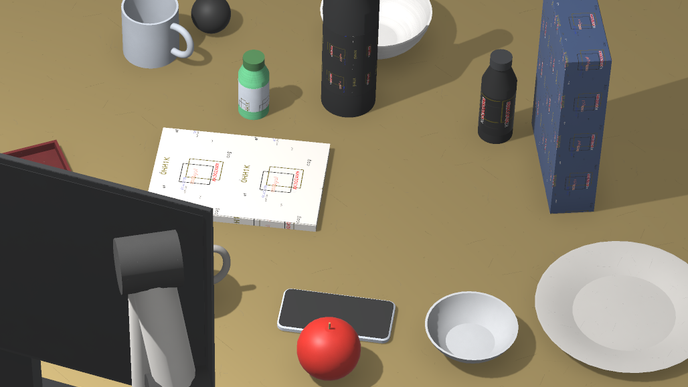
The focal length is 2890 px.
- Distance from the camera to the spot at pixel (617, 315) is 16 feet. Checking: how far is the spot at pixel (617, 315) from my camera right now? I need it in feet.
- 16 feet
